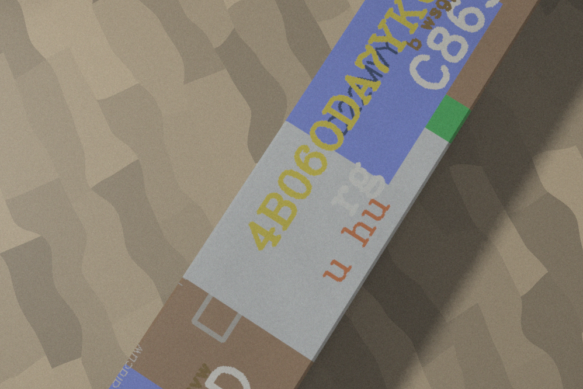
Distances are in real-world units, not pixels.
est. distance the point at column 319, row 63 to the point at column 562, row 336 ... 11.7 centimetres
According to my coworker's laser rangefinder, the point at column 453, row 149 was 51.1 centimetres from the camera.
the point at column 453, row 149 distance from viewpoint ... 51.1 centimetres
